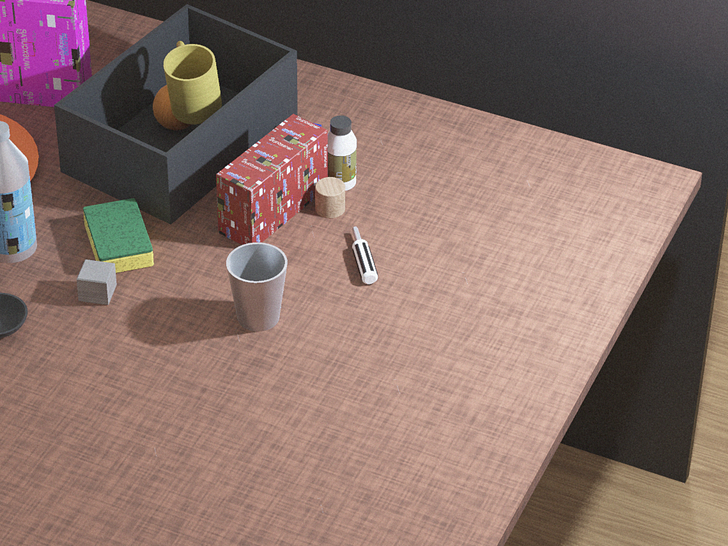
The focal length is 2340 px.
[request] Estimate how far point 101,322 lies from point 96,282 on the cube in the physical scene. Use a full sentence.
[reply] The straight-line distance between point 96,282 on the cube and point 101,322 is 5 cm.
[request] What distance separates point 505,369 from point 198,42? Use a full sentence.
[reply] The direct distance between point 505,369 and point 198,42 works out to 76 cm.
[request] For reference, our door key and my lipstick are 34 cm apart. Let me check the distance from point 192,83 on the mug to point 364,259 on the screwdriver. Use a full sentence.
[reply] The segment joining point 192,83 on the mug and point 364,259 on the screwdriver has a length of 35 cm.
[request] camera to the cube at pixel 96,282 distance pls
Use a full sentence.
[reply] Relative to the camera, the cube at pixel 96,282 sits at a depth of 311 cm.
